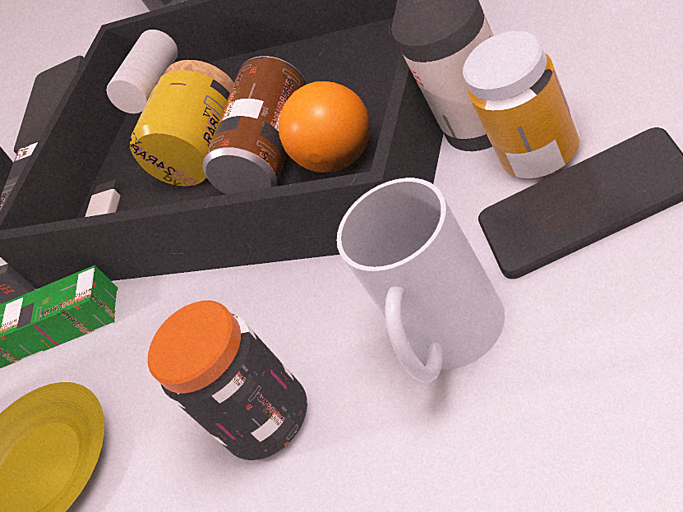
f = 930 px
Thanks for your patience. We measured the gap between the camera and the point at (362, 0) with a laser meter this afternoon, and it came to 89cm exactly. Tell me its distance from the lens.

89cm

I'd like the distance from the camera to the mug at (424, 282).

55.5cm

